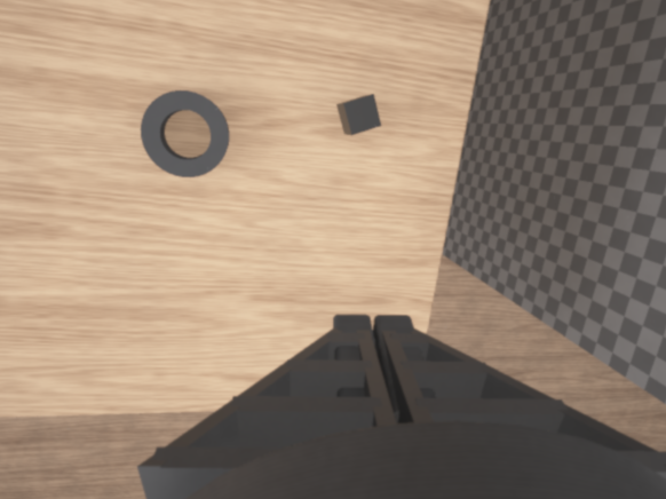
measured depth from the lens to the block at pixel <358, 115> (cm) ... 29
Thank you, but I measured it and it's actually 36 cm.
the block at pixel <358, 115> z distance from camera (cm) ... 36
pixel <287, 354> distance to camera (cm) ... 45
